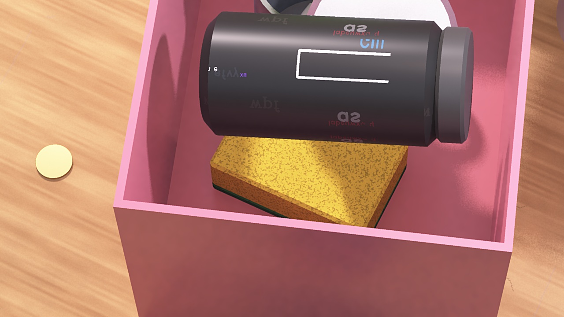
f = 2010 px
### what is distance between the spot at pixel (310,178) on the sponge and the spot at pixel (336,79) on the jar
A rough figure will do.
14 centimeters

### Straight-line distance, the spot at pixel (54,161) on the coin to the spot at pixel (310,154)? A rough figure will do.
16 centimeters

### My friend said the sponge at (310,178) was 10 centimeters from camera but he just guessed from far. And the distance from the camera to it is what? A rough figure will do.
115 centimeters

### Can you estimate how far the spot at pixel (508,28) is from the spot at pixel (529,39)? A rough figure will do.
19 centimeters

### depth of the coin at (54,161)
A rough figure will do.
120 centimeters

